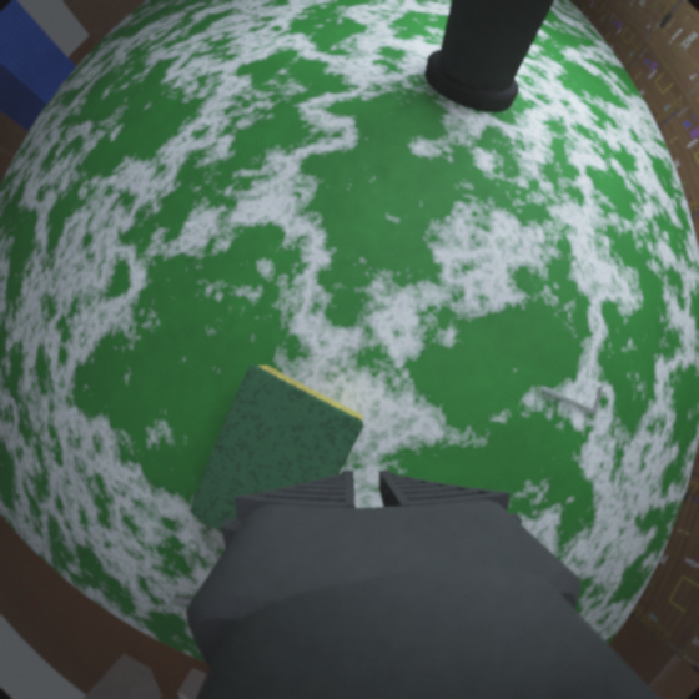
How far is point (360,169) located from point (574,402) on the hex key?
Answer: 22.4 cm
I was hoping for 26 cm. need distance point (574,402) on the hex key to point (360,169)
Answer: 22.4 cm
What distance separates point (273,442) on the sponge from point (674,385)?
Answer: 35.3 cm
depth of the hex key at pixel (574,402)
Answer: 16.9 cm
